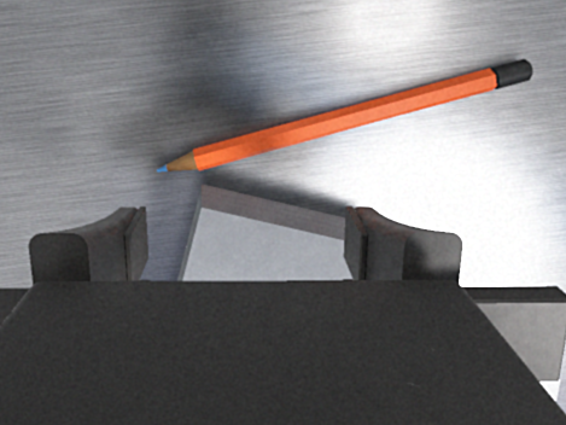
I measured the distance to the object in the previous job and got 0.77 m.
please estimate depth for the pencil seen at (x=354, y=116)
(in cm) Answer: 18 cm.
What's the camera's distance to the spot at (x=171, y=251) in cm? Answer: 19.4 cm.
